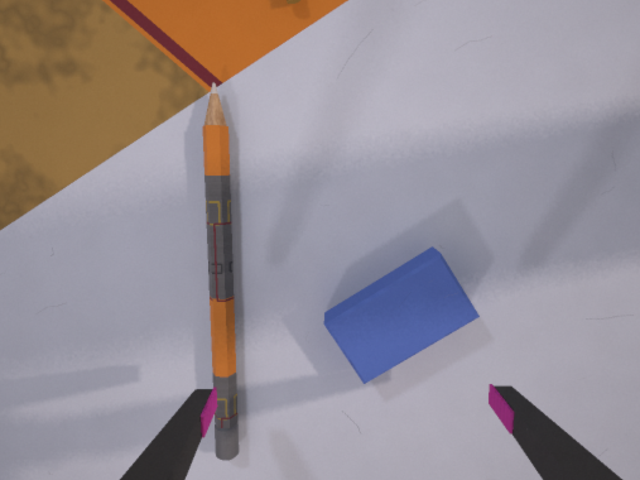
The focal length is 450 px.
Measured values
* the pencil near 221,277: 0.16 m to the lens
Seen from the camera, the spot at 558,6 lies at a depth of 0.15 m.
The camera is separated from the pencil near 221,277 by 0.16 m.
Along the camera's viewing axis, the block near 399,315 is 0.15 m out.
